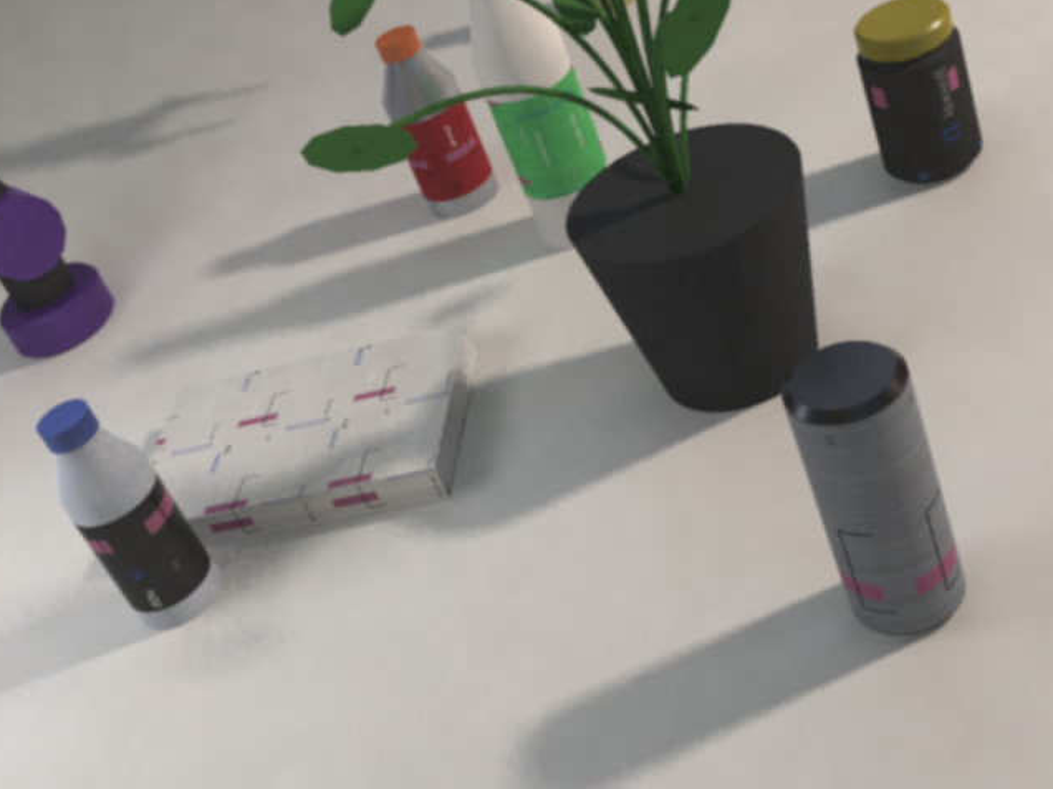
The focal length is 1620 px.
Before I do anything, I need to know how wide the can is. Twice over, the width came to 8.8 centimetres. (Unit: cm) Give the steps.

Real size ≈ 8.8 cm (given)
There's nothing to calculate: the width is 8.8 cm.
